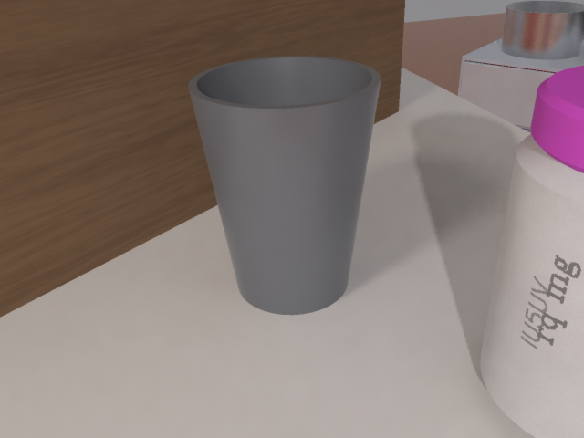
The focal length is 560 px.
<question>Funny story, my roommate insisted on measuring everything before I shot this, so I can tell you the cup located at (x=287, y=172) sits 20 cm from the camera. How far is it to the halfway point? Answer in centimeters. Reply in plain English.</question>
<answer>That would be 10 cm.</answer>
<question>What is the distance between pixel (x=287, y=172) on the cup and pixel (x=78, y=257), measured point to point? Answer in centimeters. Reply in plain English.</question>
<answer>It comes to 12.9 cm.</answer>
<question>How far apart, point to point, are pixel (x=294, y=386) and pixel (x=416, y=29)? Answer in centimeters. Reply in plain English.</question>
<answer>I get 520.2 cm.</answer>
